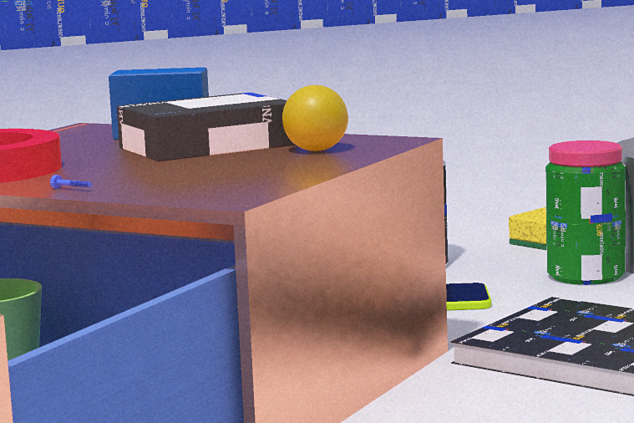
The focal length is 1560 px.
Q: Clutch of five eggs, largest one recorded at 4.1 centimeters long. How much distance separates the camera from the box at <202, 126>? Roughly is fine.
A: ~121 centimeters
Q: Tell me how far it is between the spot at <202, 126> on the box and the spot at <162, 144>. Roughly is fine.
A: ~4 centimeters
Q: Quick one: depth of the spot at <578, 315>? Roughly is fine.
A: ~131 centimeters
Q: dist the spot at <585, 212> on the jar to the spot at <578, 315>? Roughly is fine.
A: ~18 centimeters
